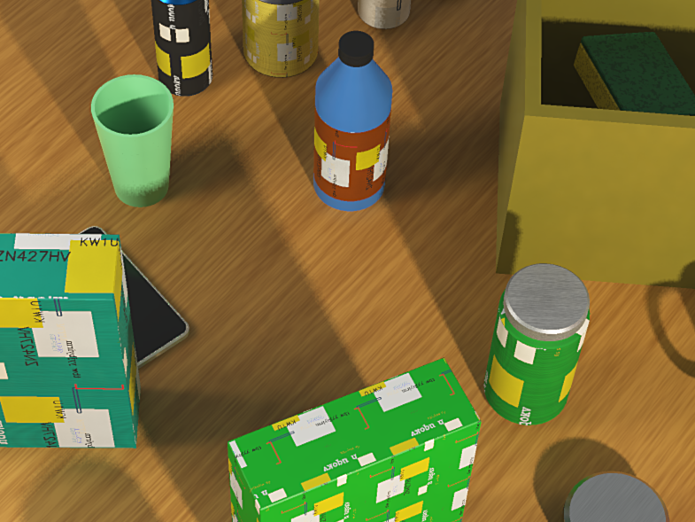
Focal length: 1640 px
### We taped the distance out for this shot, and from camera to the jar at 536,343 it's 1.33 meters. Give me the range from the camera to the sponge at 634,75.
1.465 meters.

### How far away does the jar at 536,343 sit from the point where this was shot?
1.33 meters.

